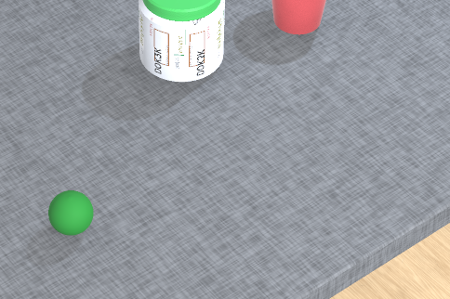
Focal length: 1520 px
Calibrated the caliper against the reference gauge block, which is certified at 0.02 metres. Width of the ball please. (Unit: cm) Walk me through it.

Distance from the camera ~ 133.2 cm
Edge pixels: (55, 197), (86, 228)
Size in the image = sqrt((86 - 55)**2 + (228 - 197)**2) = 44 px
True size = distance from the camera * size in the image / focal length = 133.2 * 44 / 1520 = 3.9 cm
